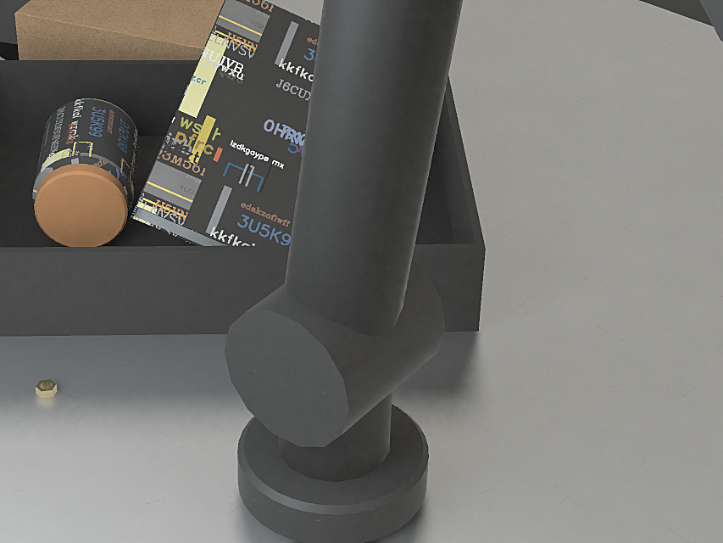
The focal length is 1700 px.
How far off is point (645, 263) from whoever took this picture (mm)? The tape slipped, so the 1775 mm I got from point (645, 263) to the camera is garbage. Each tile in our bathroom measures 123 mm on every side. 1372 mm.
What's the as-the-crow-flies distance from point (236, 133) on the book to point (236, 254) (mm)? 129 mm.
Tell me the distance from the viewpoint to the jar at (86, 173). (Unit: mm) 1313 mm.
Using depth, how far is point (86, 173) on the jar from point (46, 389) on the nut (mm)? 193 mm.
